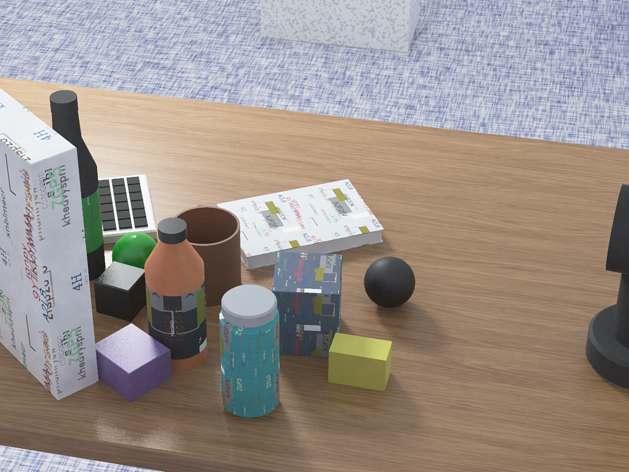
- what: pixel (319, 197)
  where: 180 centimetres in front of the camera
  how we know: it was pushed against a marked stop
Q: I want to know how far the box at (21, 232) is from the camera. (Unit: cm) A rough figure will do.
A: 142 centimetres.
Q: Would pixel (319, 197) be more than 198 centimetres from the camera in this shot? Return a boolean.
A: False
